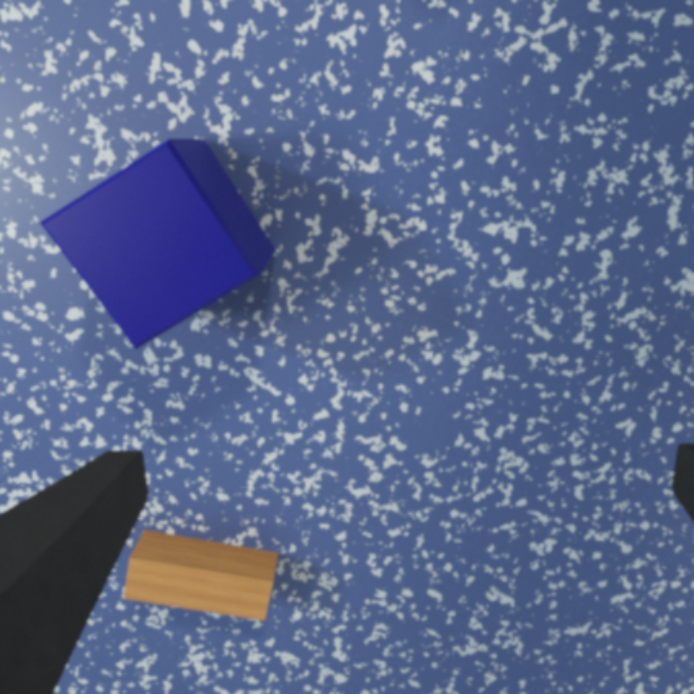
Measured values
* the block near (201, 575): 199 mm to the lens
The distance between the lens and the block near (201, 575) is 199 mm.
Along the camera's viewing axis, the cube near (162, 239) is 141 mm out.
